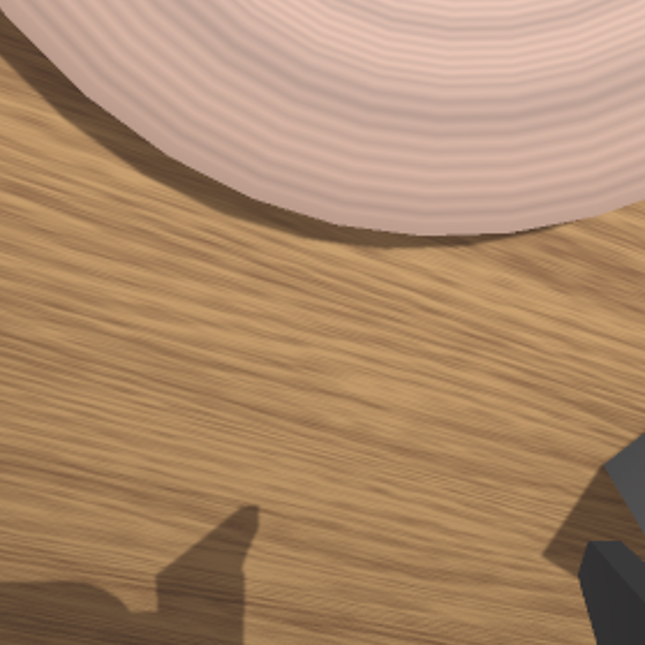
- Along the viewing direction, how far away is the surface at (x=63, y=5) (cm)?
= 16.2
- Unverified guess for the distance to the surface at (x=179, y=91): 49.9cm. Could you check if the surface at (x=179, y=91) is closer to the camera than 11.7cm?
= no
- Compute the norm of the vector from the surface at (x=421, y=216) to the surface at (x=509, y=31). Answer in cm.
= 4.4
